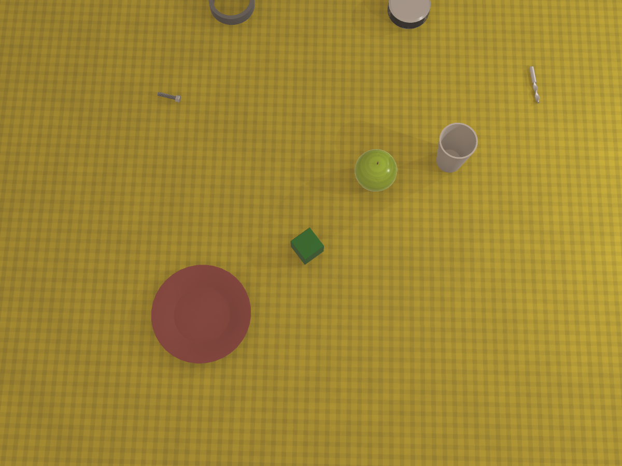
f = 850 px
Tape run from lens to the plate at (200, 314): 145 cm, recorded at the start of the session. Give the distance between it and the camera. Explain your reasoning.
Distance = 145.0 cm (your figure)
Answer: 145.0 cm
